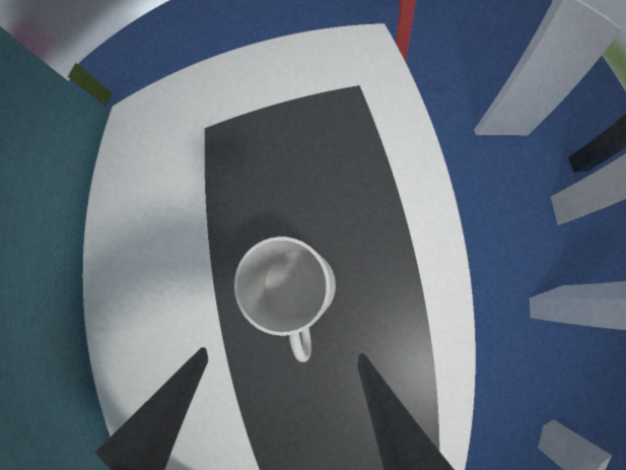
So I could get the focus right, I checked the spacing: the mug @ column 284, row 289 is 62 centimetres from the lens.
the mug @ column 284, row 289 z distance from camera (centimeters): 62
